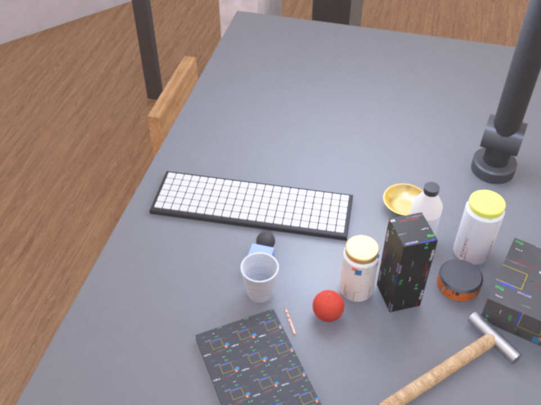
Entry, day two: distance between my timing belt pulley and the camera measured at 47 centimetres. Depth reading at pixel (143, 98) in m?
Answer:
3.07 meters
